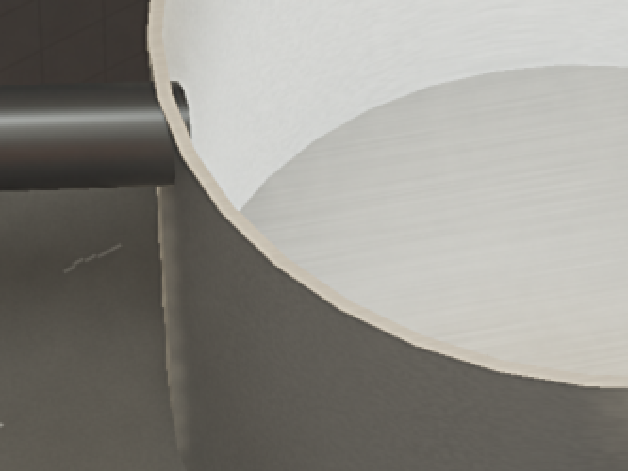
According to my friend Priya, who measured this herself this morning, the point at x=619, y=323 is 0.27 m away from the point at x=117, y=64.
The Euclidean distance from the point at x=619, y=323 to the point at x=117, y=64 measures 0.27 m.
